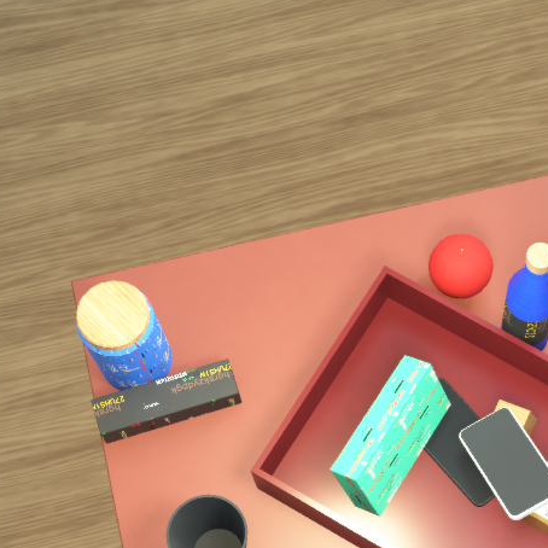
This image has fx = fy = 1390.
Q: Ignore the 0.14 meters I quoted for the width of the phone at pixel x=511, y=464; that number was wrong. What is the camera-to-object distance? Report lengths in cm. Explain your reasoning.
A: Physical size ≈ 6.8 cm
Opposite edges: (485, 479), (535, 447)
Apparent size = √((535 - 485)² + (479 - 447)²) = 59 px
Distance = focal length × physical size / apparent size = 1390 × 6.8 / 59 = 160.2 cm
